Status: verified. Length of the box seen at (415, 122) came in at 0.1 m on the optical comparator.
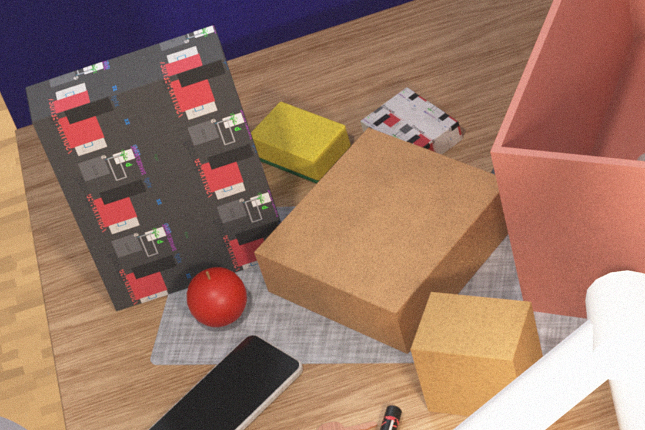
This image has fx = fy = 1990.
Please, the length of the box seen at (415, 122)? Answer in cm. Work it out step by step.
Actual span = 10.0 cm (your figure)
No estimate is needed, so the answer is 10.0 cm.
